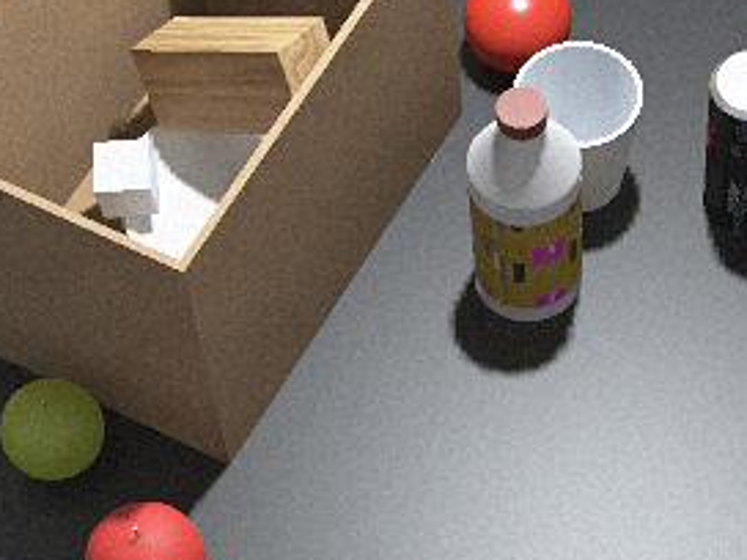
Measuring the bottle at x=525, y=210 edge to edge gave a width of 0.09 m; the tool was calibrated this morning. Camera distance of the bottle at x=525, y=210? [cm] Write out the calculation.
True span = 9.0 cm (your figure)
Edge pixels: (470, 203), (580, 203)
Apparent span = 580 - 470 = 110 px
Focal length ~ 2770 px
Distance = focal length * true span / apparent span = 2770 * 9.0 / 110 = 226.6 cm
